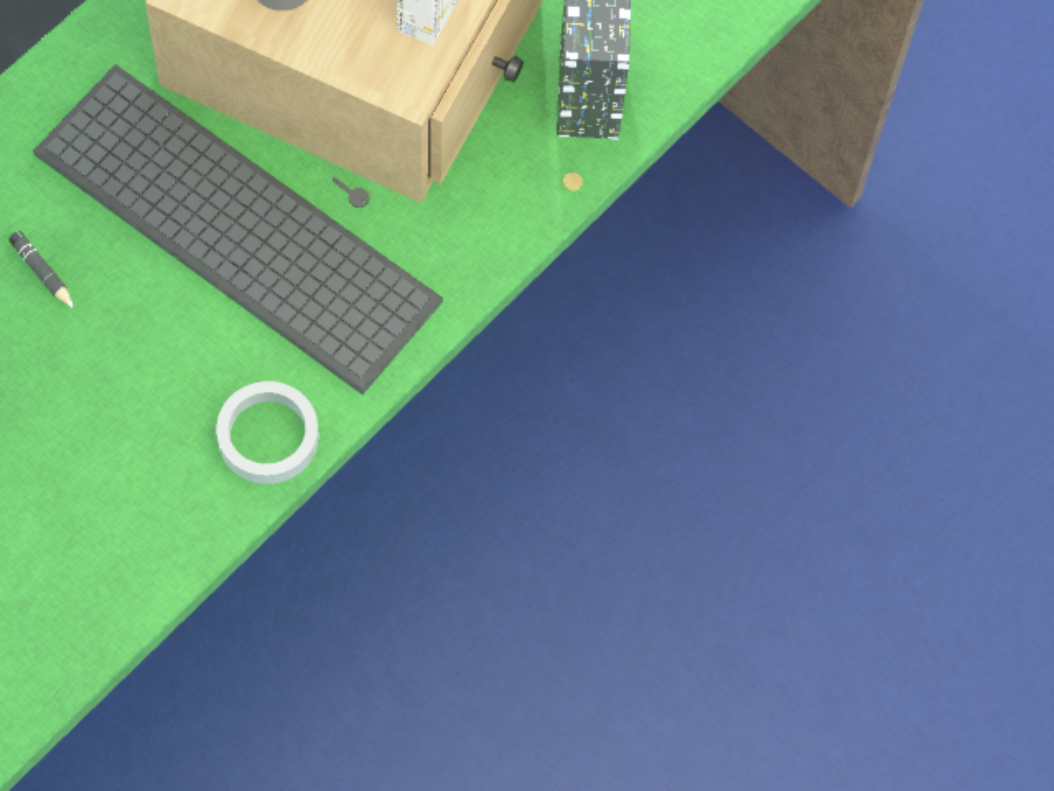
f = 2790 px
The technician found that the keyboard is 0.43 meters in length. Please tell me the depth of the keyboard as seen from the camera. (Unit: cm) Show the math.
Physical size ≈ 43.0 cm (given)
Endpoints: (75, 107), (404, 347)
Apparent size = √((404 − 75)² + (347 − 107)²) = 407 px
Distance from the camera = focal length × physical size ÷ apparent size = 2790 × 43.0 ÷ 407 = 294.8 cm
